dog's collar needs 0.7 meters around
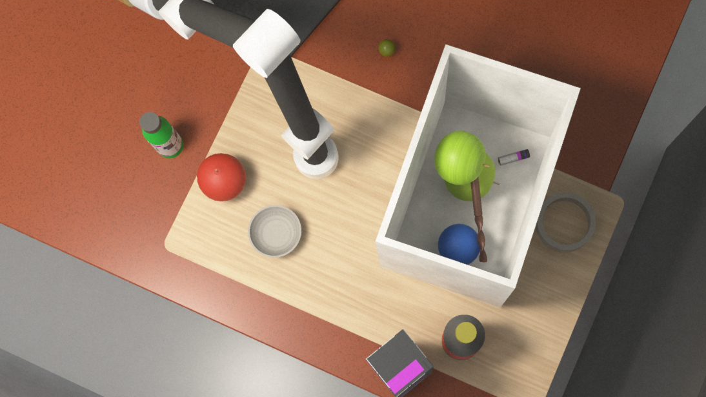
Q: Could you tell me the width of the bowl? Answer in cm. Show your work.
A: Distance from the camera ≈ 153.9 cm
Edges: (248, 231), (301, 231)
Size in the image = 301 - 248 = 53 px
Focal length ≈ 970 px
True size = distance from the camera · size in the image / focal length = 153.9 · 53 / 970 = 8.4 cm
